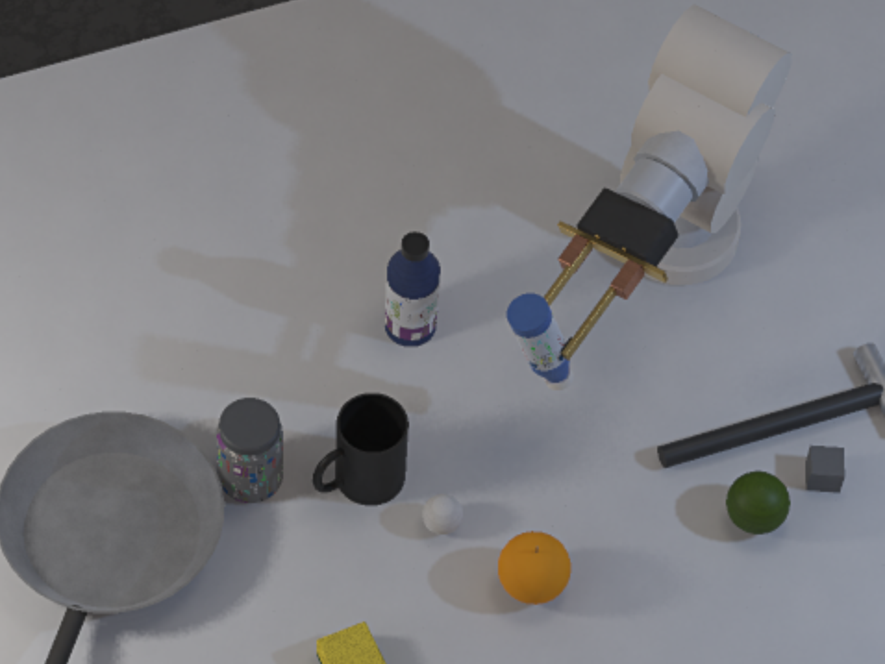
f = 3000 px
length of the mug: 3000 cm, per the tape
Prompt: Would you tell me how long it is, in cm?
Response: 3000 cm can't be right. It looks like about 12 cm.

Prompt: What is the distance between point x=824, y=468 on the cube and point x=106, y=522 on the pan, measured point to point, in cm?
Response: 76 cm

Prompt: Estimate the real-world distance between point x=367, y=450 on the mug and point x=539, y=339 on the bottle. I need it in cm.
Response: 27 cm

